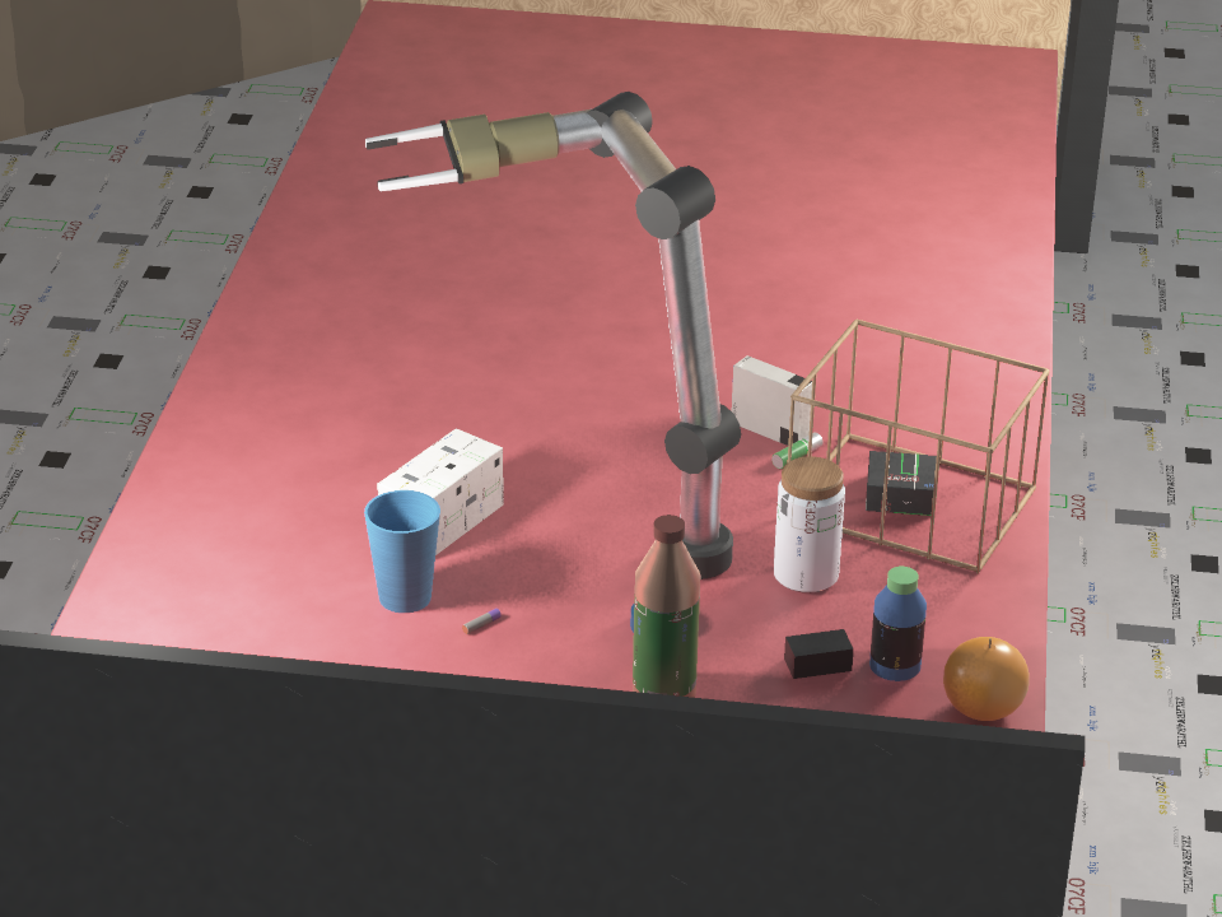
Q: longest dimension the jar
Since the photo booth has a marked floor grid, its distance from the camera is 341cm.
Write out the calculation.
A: Distance from the camera: about 341.0 cm (from the question)
Edges: (805, 592), (813, 458)
Apparent size = sqrt((813 - 805)^2 + (592 - 458)^2) = 134 px
Focal length: about 2860 px
True size = distance from the camera * apparent size / focal length = 341.0 * 134 / 2860 = 16.0 cm
